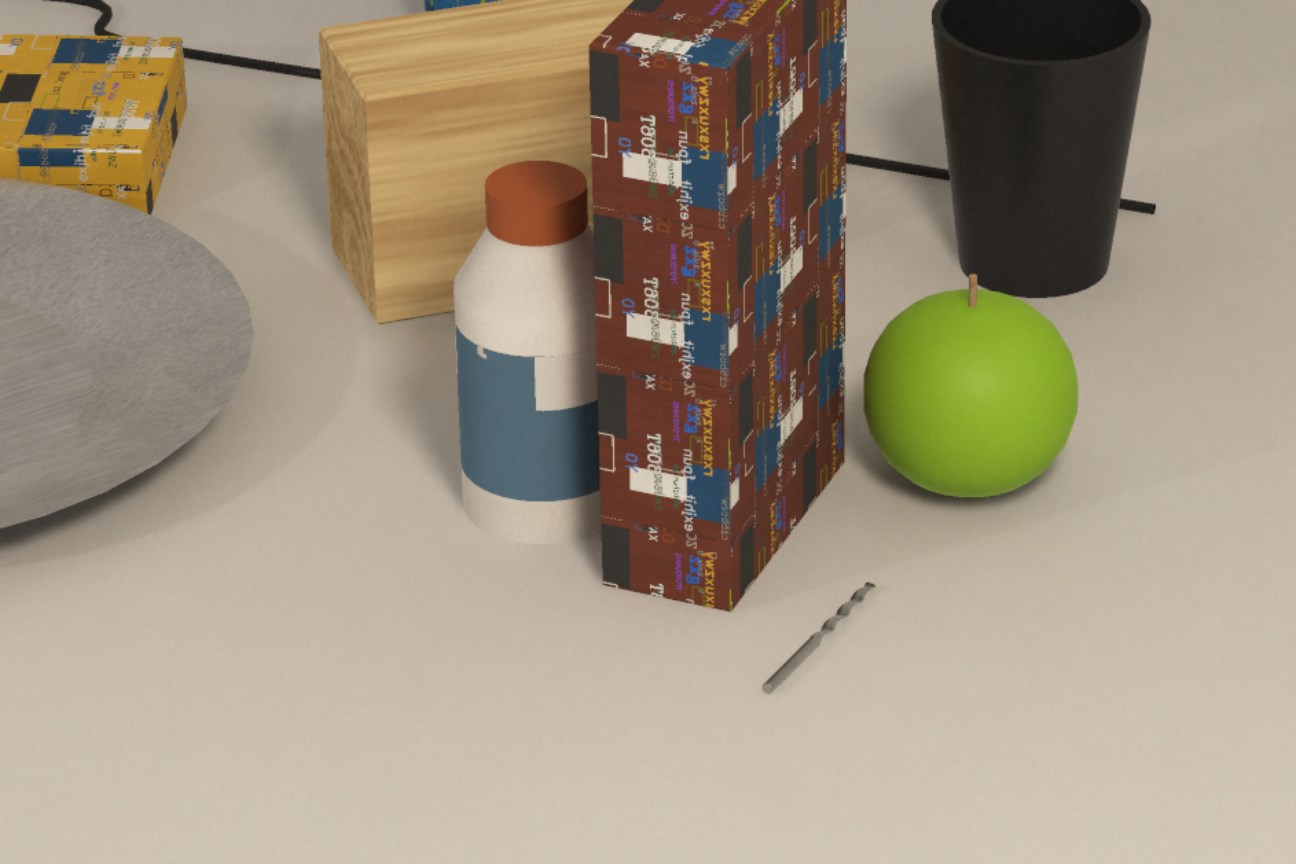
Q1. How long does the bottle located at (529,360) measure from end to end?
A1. approximately 0.12 meters

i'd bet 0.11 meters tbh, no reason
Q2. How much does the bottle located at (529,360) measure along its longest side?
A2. approximately 0.12 meters

